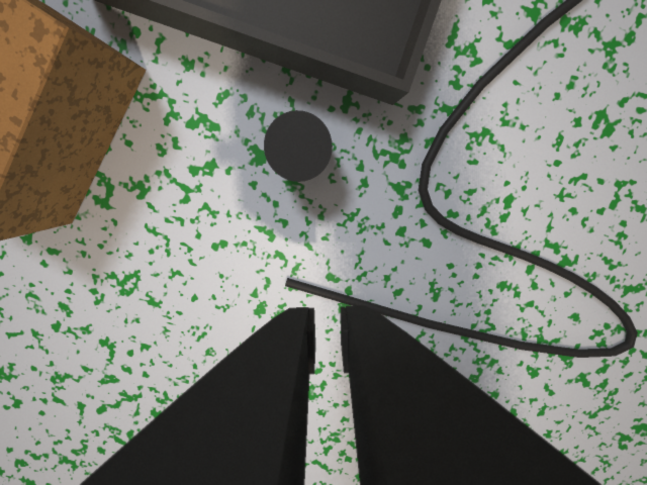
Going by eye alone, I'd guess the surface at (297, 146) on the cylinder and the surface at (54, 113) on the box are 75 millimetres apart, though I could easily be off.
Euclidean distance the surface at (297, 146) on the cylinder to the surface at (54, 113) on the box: 97 millimetres.
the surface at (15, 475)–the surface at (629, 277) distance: 417 millimetres.
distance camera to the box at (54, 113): 131 millimetres.
